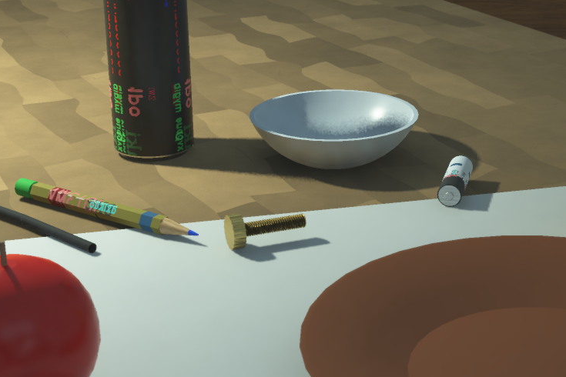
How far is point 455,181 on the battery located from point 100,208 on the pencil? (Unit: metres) My estimate is 0.205 meters.
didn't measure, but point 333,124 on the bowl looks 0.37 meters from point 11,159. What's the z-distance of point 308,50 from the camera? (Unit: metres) I'd say 1.051 meters.
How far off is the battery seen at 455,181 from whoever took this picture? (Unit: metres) Around 0.706 meters.
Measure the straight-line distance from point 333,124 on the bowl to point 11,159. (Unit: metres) It comes to 0.216 meters.
